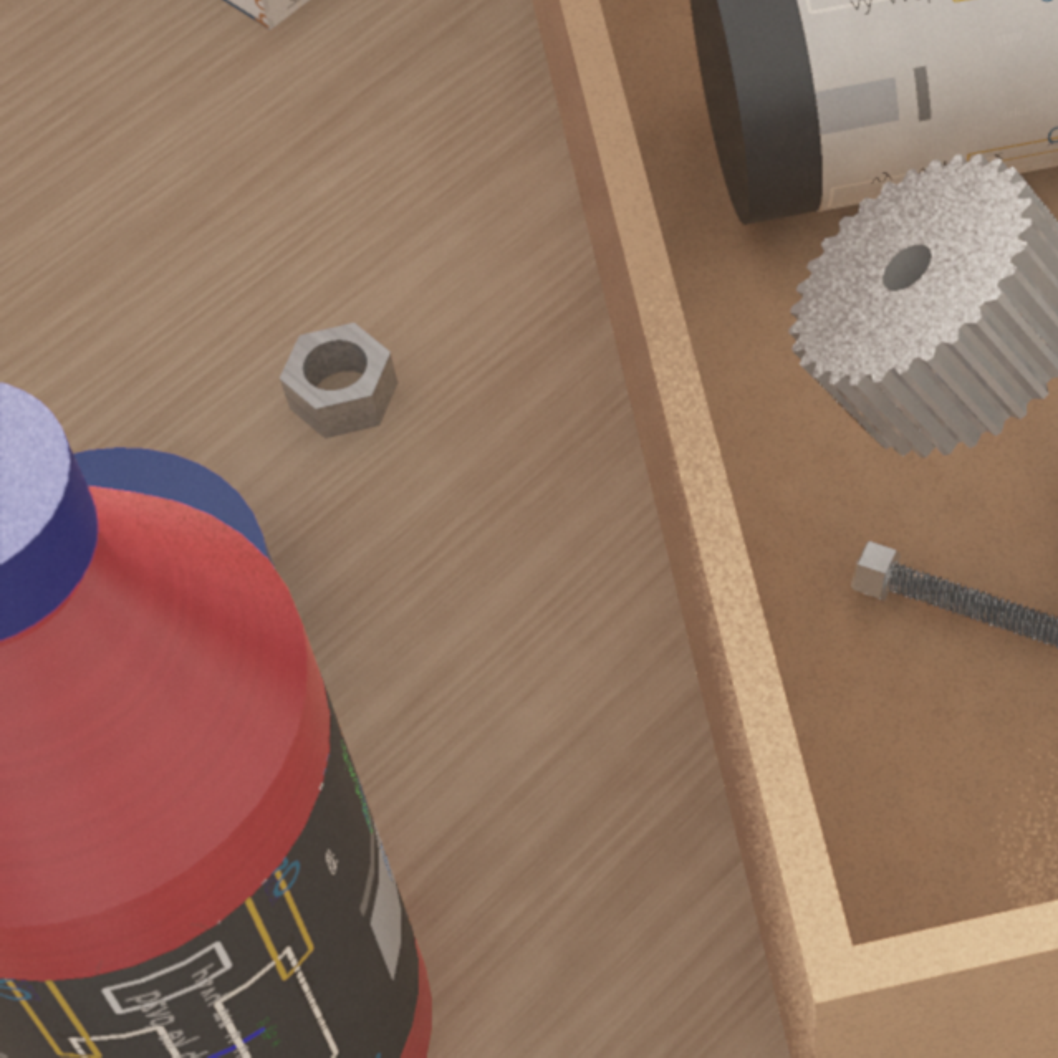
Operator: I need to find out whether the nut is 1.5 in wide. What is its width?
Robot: 0.8 in
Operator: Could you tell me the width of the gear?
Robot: 1.8 in
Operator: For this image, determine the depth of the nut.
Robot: 19.1 in
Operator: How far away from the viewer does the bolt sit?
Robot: 17.5 in
